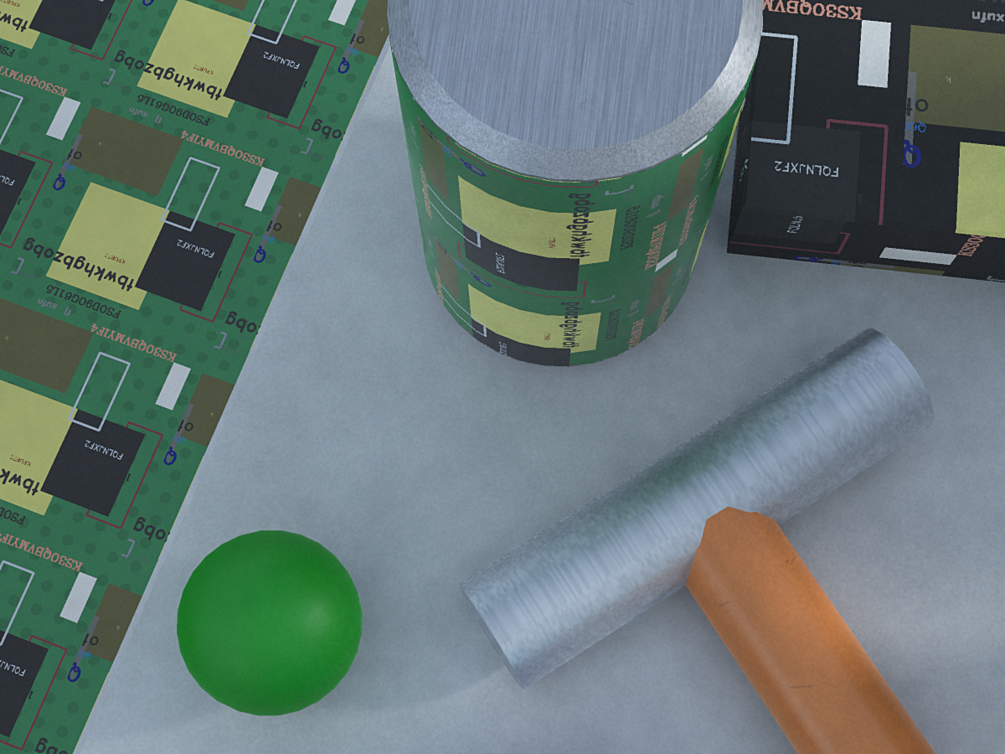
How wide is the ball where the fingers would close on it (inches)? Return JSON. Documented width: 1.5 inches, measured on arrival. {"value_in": 1.5}
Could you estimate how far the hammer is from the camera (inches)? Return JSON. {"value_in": 13.9}
